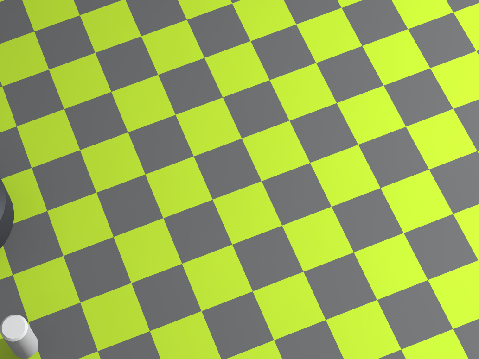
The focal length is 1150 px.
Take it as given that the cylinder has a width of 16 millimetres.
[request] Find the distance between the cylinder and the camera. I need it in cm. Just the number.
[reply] 68
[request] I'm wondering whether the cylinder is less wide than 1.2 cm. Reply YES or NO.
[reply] NO
